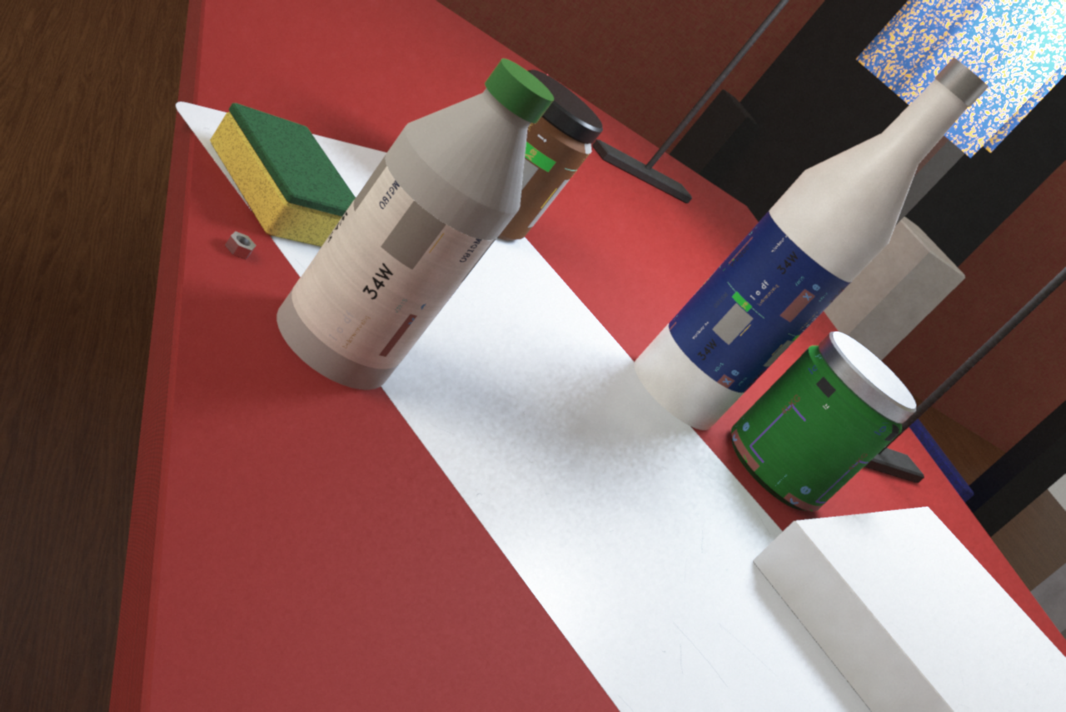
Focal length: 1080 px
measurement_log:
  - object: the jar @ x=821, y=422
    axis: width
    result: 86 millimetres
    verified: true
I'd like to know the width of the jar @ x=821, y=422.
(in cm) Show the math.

Actual size ≈ 8.6 cm (as stated)
Answer: 8.6 cm
